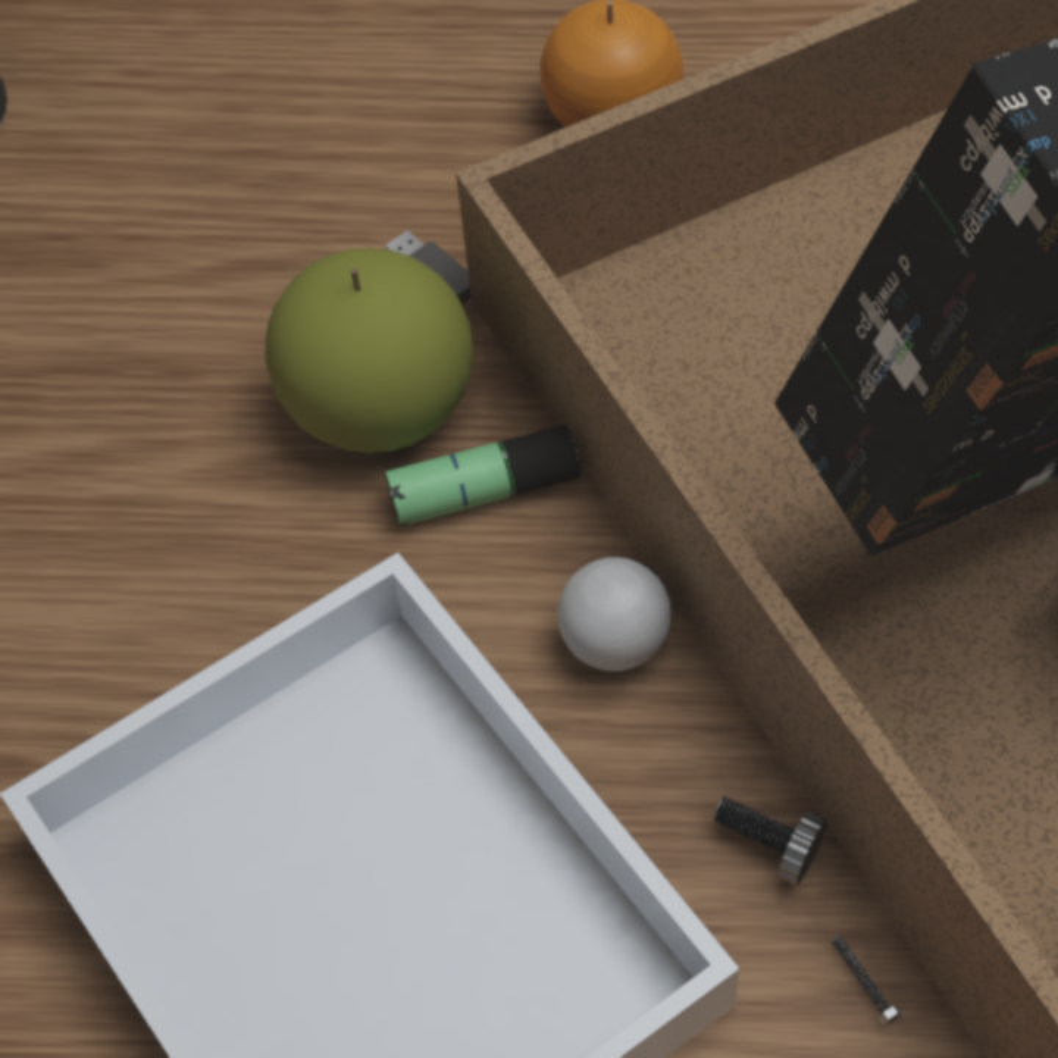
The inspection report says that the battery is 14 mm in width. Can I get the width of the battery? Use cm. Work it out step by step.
Real span = 1.4 cm, as given
No estimate is needed, so the answer is 1.4 cm.
